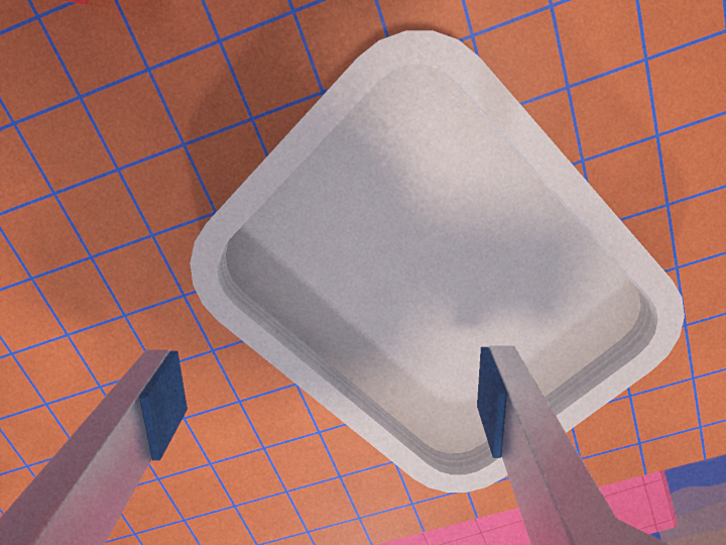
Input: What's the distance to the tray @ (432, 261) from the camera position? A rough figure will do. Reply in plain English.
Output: Approximately 14 centimetres.
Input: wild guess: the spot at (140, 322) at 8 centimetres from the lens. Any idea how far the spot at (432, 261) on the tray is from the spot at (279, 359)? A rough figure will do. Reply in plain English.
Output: Around 5 centimetres, point to point.
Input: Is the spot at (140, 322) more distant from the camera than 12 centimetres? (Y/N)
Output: Y.
